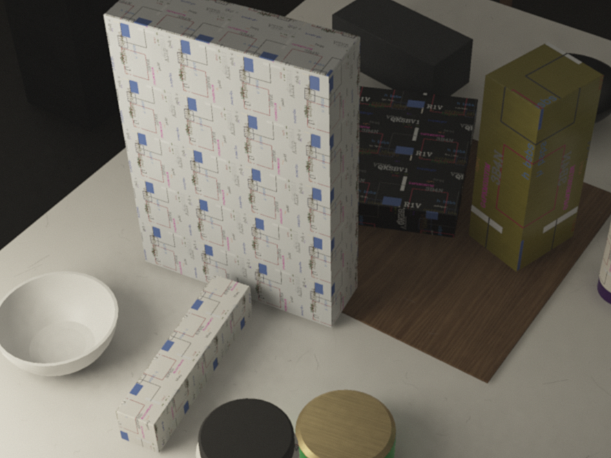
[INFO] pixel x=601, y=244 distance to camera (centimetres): 118
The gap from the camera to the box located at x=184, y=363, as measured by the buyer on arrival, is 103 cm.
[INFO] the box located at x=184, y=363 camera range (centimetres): 103
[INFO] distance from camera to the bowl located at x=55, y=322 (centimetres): 112
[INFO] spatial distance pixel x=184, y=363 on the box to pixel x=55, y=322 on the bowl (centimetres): 16
